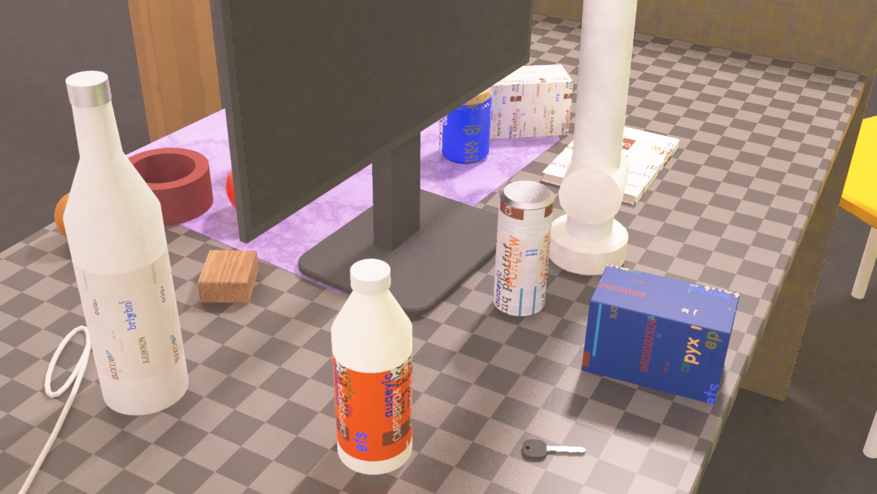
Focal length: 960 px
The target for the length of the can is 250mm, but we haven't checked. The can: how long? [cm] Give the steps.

Distance from the camera: about 94.9 cm
Edges: (517, 316), (528, 181)
Apparent size = sqrt((528 - 517)^2 + (316 - 181)^2) = 135 px
Actual size = distance from the camera * apparent size / focal length = 94.9 * 135 / 960 = 13.3 cm
